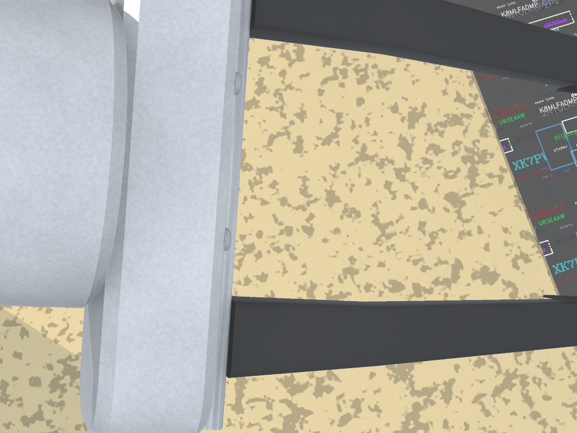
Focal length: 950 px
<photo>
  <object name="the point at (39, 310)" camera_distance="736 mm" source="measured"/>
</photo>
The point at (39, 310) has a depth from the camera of 736 mm.
